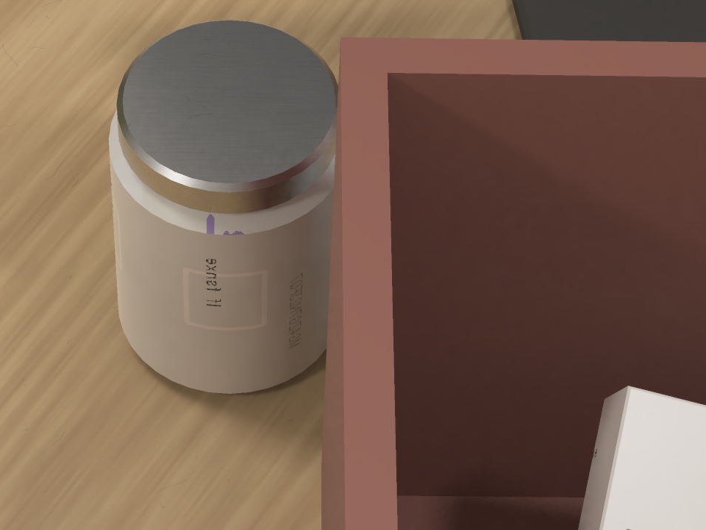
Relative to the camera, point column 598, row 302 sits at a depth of 861 mm.
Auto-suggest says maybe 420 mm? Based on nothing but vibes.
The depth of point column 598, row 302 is 861 mm.
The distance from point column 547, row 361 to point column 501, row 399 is 25 mm.
